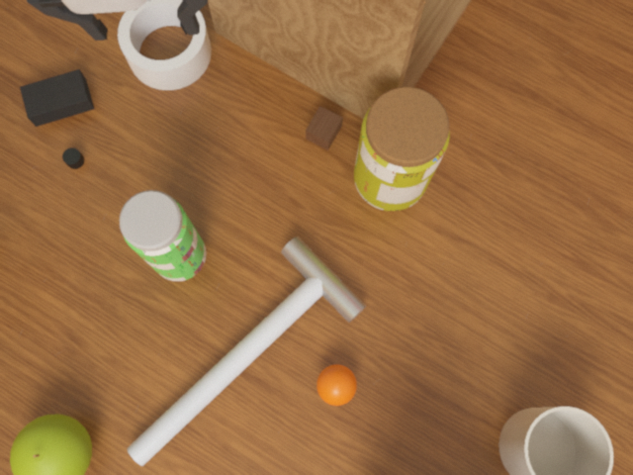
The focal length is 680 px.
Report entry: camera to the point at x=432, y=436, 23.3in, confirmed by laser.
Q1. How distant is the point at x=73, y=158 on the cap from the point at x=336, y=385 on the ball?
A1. 12.7in

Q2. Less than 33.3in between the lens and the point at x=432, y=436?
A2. yes

